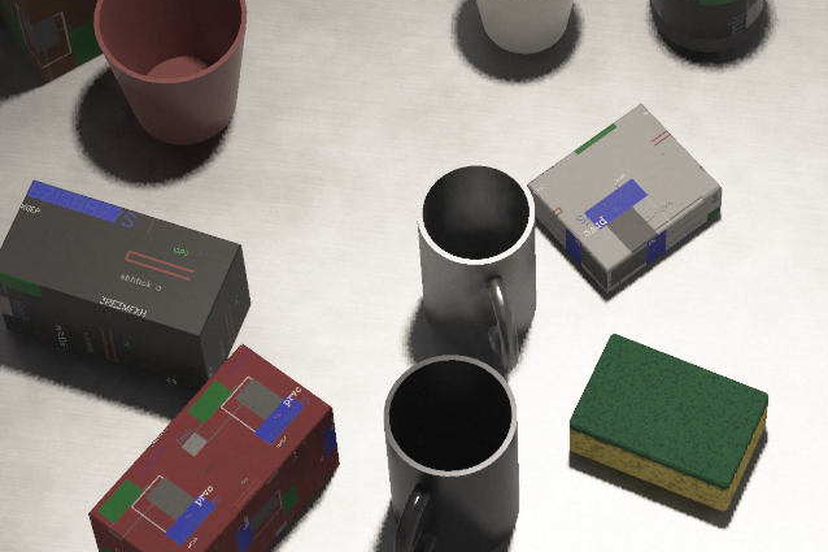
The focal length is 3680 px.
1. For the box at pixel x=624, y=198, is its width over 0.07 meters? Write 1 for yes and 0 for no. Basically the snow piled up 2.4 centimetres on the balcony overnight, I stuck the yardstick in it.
1
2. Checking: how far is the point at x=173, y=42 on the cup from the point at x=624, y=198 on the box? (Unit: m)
0.29 meters
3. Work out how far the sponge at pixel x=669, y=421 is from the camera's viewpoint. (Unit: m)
2.06 meters
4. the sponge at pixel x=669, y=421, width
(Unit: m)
0.07 meters
